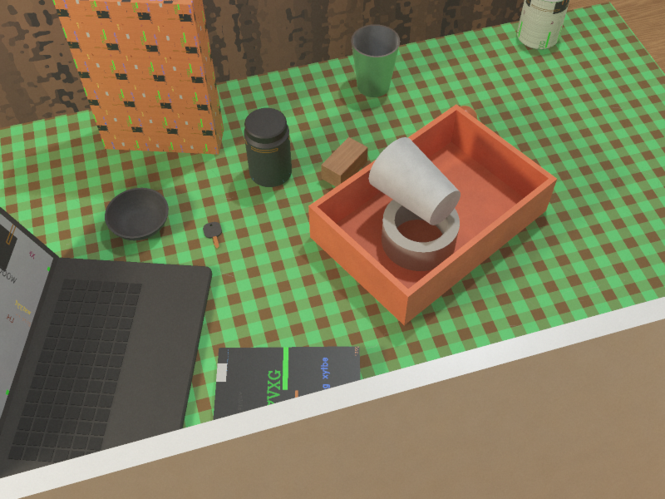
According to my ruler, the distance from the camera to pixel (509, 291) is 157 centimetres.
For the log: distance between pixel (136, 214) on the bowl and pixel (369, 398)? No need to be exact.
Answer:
91 centimetres
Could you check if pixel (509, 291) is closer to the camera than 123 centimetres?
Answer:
no
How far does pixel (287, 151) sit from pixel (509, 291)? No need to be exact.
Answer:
53 centimetres
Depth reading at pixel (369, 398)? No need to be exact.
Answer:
92 centimetres
